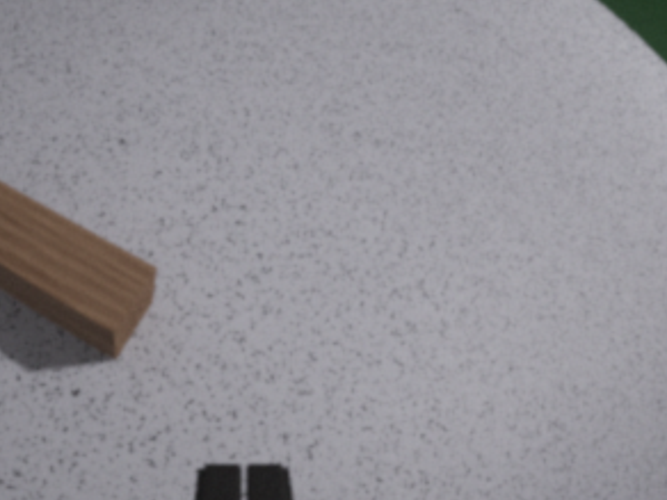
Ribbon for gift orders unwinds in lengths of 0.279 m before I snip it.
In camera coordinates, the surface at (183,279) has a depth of 0.197 m.
